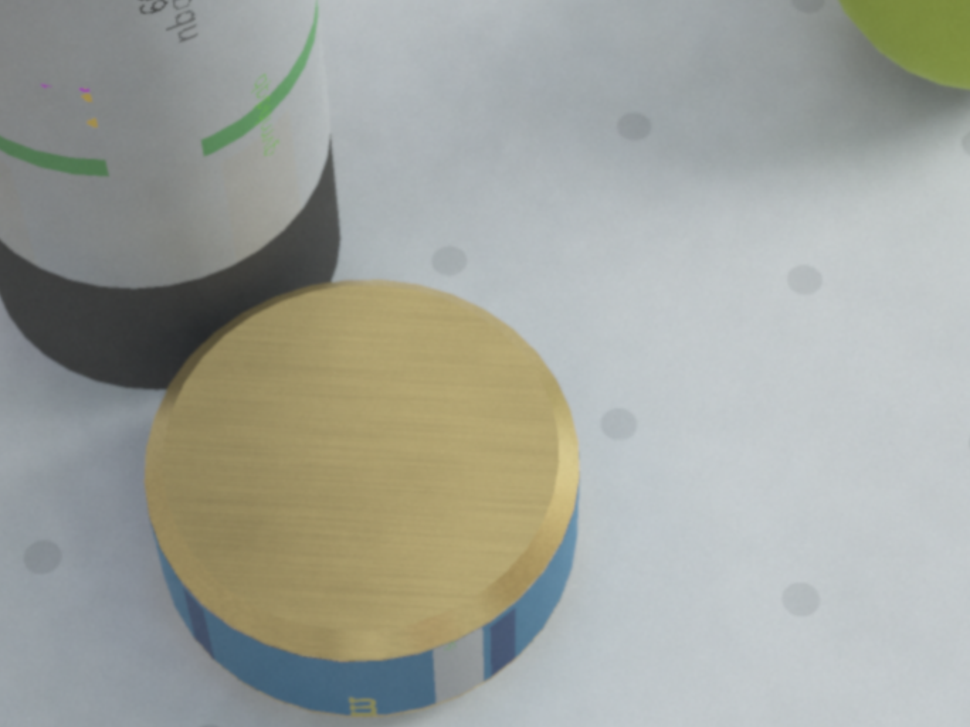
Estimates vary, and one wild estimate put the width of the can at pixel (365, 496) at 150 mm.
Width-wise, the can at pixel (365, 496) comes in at 83 mm.
